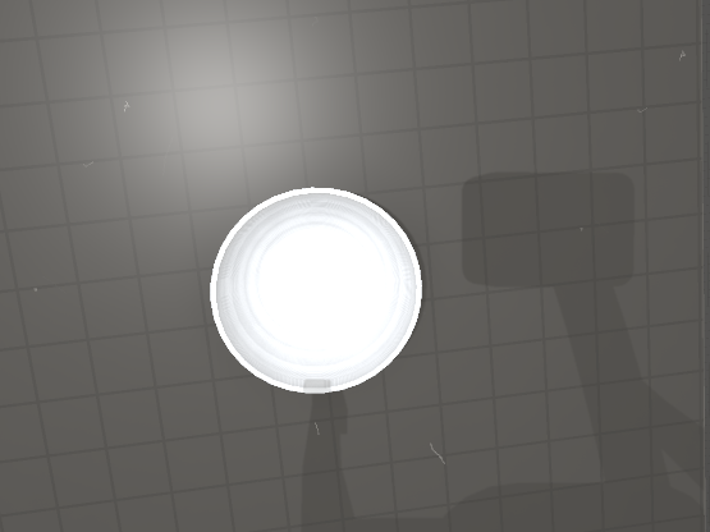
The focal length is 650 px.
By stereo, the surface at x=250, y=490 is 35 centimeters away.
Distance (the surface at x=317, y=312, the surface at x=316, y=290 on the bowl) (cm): 1
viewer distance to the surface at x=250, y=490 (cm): 35
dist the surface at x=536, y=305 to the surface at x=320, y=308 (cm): 11
